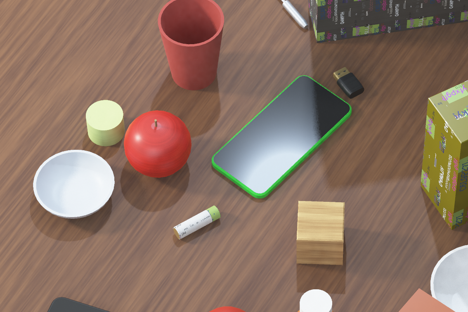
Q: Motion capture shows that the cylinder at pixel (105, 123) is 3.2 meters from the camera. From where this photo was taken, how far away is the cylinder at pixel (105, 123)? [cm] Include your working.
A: Depth = 320.0 cm (given)
No estimate is needed, so the answer is 320.0 cm.
